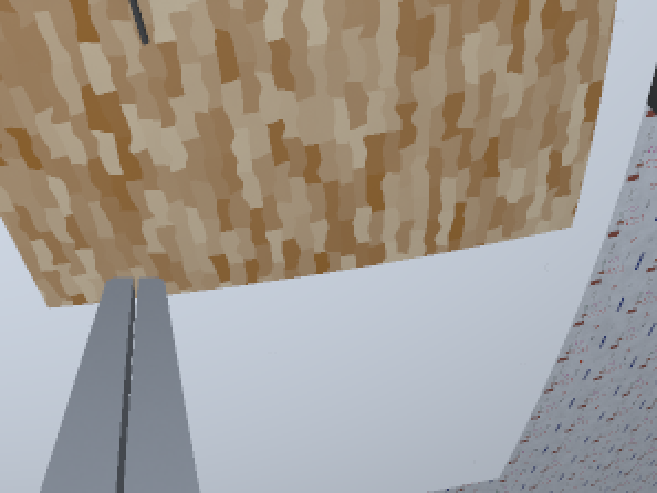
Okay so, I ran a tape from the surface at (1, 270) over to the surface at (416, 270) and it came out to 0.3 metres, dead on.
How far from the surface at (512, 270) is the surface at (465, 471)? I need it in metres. Approximately 0.39 metres
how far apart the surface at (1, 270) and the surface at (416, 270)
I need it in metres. 0.3 metres
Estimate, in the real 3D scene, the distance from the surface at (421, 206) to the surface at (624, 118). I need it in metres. Approximately 0.15 metres
